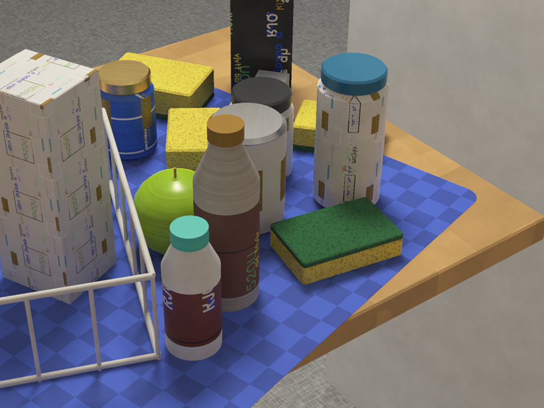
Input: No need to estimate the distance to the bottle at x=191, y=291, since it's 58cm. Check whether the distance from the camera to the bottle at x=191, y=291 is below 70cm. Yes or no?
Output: Yes.
